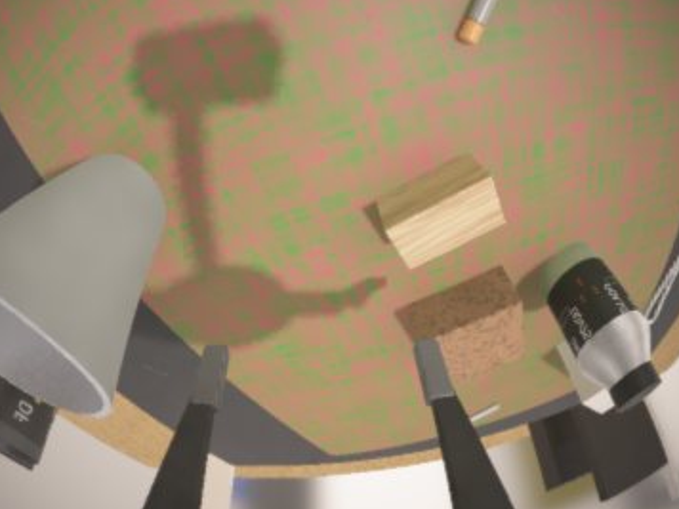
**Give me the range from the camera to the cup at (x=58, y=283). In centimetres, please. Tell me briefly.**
6.4 cm or so.

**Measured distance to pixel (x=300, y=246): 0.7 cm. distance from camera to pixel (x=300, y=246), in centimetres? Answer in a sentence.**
It looks closer to 16.1 cm, so I'd double-check that 0.7 cm.

